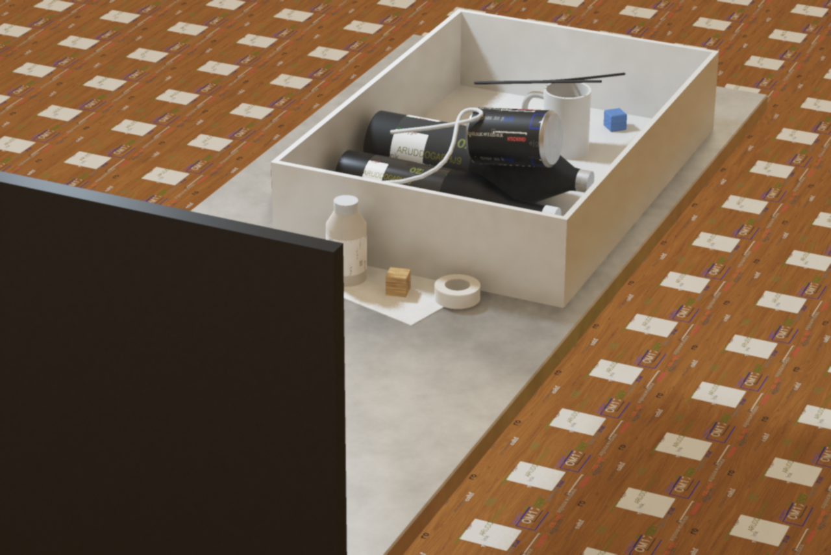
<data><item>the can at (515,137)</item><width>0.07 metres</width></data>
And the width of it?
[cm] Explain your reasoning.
True span = 7.0 cm (from the question)
There's nothing to calculate: the width is 7.0 cm.
